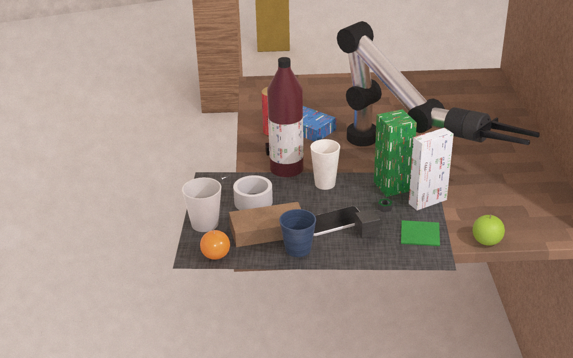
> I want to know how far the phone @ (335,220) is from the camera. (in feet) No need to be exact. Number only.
6
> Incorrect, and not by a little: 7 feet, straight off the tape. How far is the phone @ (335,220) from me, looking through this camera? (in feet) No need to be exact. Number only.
7
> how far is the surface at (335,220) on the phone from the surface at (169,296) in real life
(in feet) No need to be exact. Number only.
4
